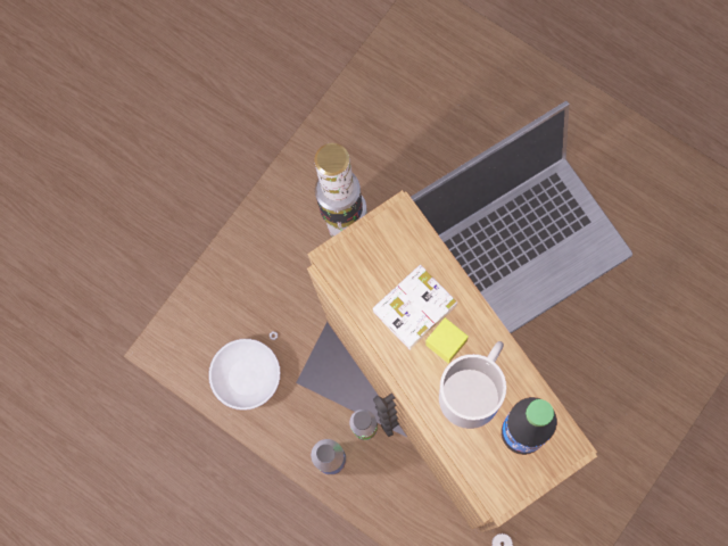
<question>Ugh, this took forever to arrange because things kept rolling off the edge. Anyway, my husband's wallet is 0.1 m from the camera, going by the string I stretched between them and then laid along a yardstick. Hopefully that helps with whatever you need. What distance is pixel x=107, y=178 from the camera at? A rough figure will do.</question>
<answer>2.9 m.</answer>
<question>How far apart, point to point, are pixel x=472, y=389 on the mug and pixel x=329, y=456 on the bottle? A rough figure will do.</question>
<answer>0.4 m.</answer>
